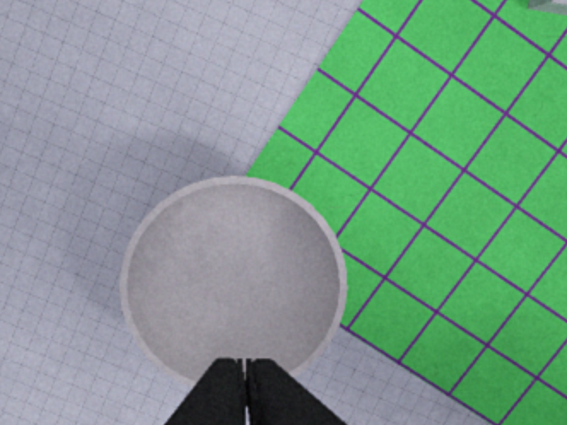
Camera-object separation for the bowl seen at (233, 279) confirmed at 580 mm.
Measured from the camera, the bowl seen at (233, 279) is 580 mm away.
